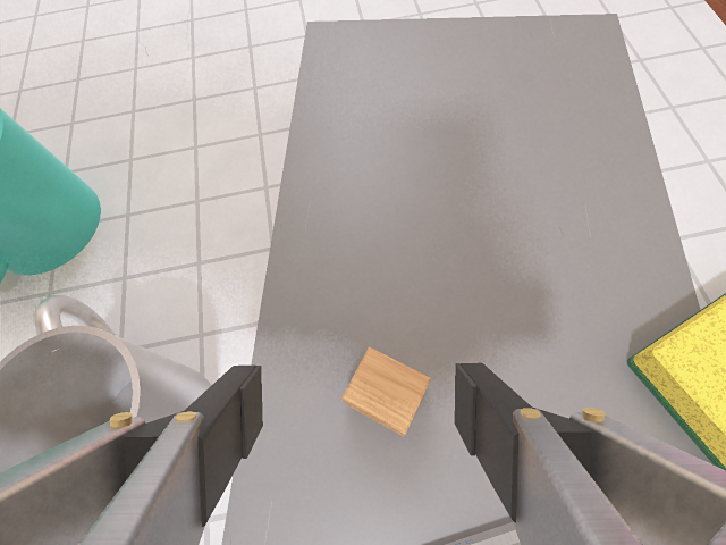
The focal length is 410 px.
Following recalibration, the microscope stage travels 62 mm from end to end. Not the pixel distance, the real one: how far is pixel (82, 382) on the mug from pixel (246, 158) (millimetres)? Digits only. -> 183
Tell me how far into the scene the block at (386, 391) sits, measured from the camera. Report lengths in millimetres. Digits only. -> 207
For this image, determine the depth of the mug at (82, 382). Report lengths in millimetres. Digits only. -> 214
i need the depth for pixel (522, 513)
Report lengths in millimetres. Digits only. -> 92
